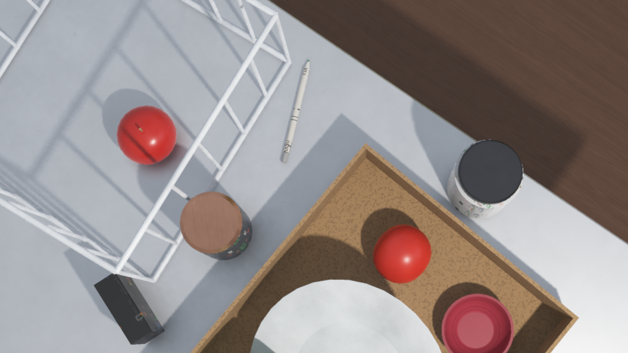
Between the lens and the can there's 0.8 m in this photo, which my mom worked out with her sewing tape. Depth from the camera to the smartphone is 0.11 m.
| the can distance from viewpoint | 0.8 m |
